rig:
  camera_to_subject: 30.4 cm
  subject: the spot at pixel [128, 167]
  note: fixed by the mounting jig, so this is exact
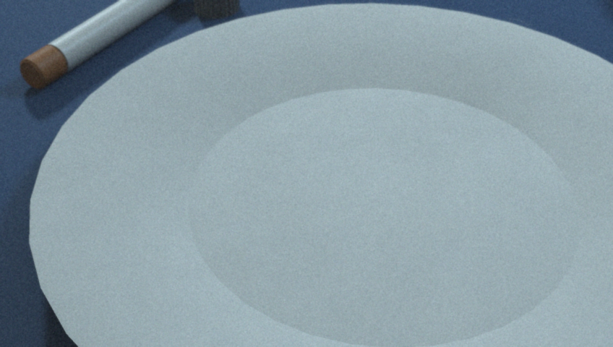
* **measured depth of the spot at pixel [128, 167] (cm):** 30.4
